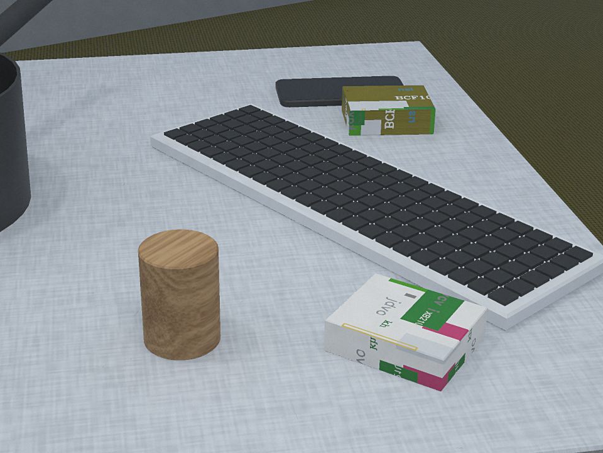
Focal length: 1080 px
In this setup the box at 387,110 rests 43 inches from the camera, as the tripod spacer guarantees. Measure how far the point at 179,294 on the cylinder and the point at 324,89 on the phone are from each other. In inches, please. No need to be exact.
21 inches

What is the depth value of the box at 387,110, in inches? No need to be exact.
43 inches

